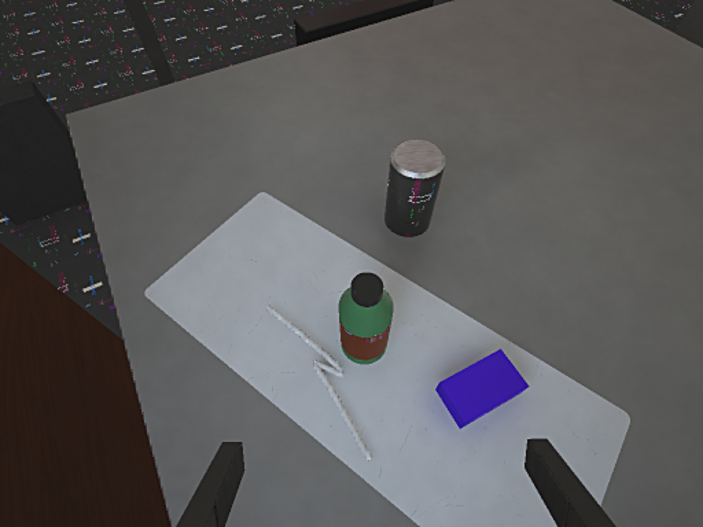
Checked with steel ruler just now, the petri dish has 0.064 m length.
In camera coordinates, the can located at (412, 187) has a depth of 0.477 m.
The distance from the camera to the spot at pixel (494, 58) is 0.808 m.
